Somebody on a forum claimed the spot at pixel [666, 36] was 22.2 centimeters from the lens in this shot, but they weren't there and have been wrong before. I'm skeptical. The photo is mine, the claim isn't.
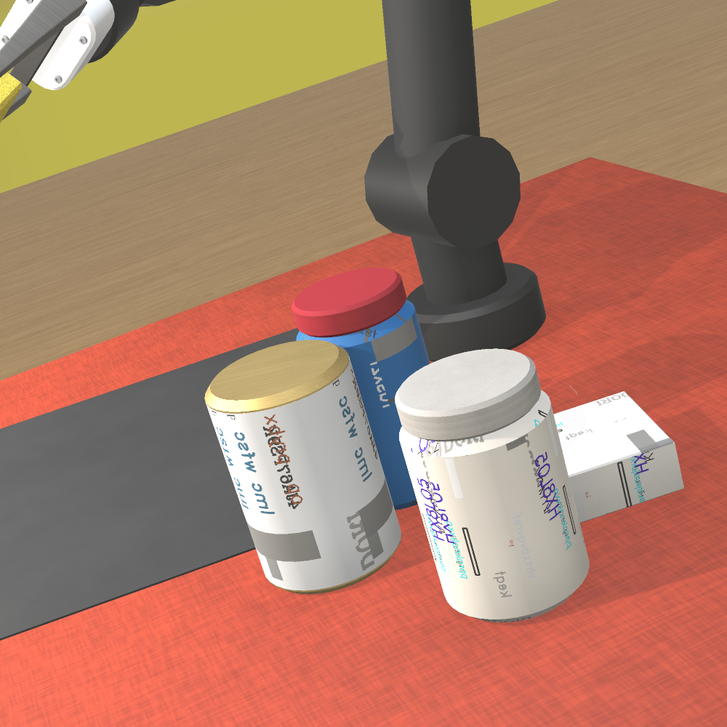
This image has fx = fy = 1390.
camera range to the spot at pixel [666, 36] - 454.1 centimeters
